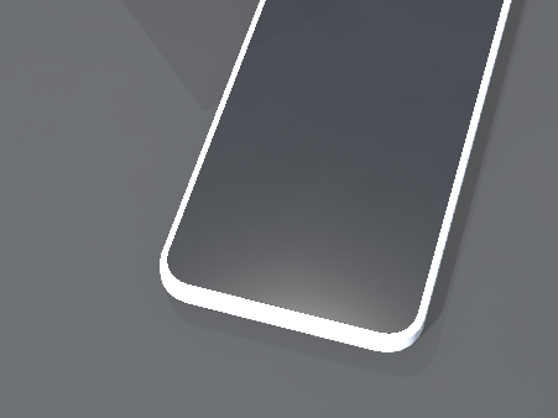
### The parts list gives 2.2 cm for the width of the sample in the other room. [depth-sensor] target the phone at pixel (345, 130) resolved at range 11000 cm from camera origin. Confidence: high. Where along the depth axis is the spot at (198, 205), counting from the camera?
49.9 cm

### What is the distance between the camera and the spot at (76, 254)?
49.9 cm

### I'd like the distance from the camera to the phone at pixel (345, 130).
About 51.6 cm, going by the photo. Is 11000 cm a typo?

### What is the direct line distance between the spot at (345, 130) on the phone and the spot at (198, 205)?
5.1 cm

